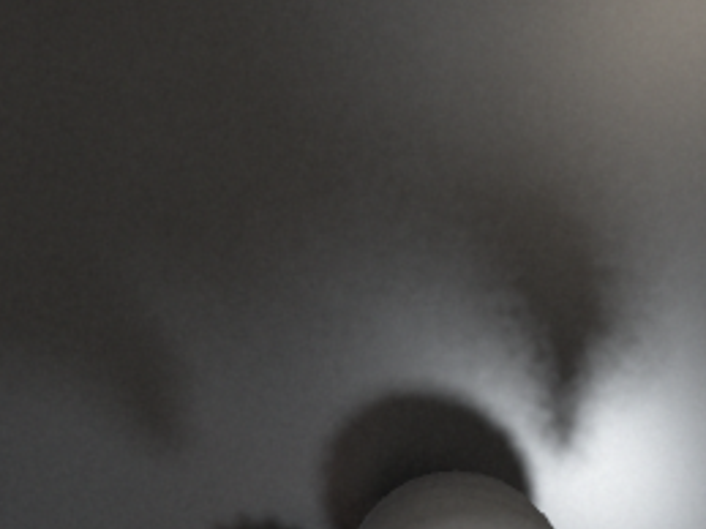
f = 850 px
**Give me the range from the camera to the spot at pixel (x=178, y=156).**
7.8 inches.

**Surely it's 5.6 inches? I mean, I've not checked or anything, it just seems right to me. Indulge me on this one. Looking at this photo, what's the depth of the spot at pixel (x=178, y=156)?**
7.8 inches.

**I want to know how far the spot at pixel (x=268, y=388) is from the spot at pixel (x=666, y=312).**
3.7 inches.

